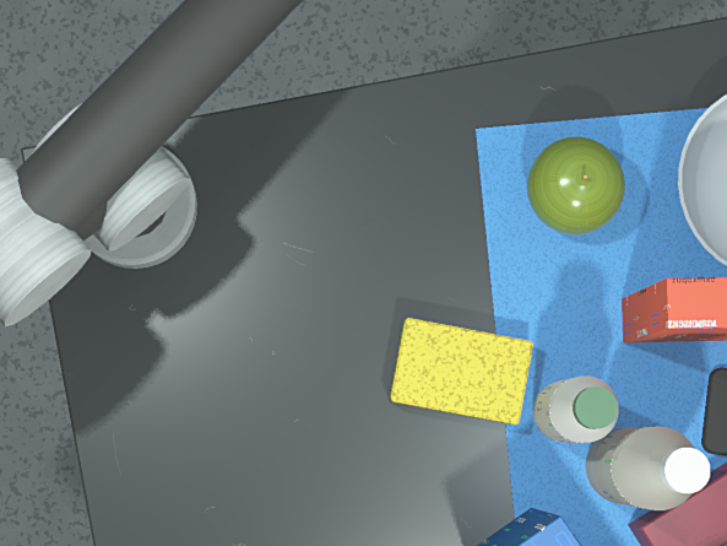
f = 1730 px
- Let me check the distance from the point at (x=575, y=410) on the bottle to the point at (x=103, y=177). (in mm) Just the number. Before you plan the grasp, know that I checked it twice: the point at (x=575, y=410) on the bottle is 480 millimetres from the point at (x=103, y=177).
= 480
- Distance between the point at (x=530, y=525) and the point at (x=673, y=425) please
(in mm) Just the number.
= 234
